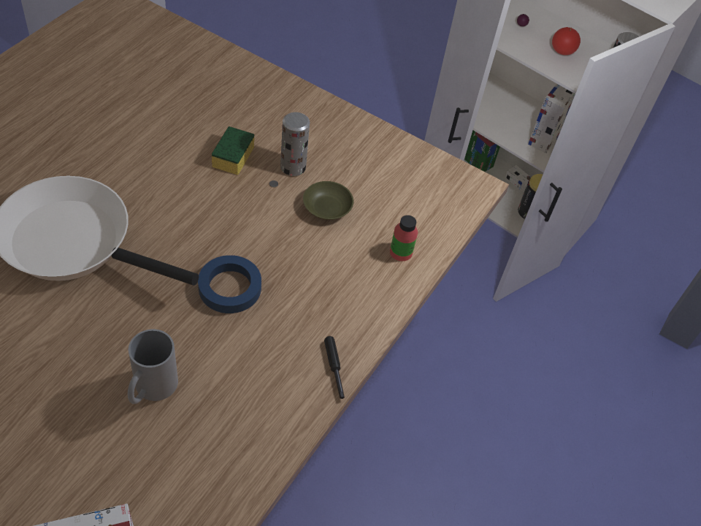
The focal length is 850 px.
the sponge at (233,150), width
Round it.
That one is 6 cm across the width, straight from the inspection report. 6 cm
